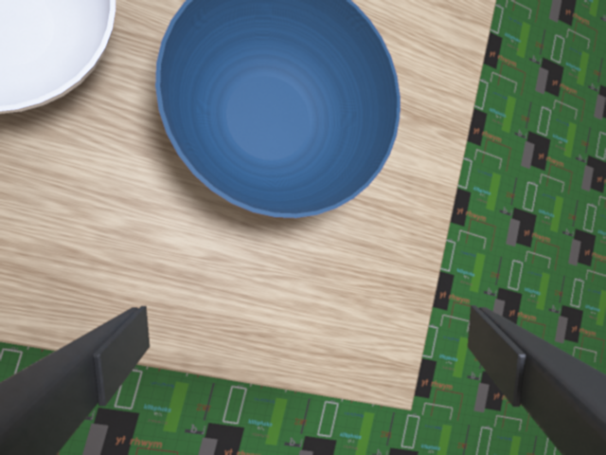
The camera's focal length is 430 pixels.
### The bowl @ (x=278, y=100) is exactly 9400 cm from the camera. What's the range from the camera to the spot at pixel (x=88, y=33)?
32 cm

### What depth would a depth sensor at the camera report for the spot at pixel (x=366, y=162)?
35 cm

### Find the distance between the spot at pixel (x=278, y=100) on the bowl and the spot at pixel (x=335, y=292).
18 cm

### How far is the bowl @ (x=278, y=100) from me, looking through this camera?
It looks closer to 38 cm, so I'd double-check that 9400 cm.

